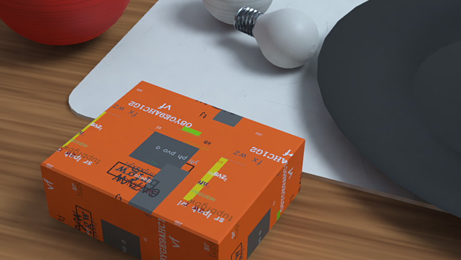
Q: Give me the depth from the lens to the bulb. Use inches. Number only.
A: 14.6
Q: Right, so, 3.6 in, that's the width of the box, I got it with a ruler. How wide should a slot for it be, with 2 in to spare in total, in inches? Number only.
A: 5.6
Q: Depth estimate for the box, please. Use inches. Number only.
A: 11.5
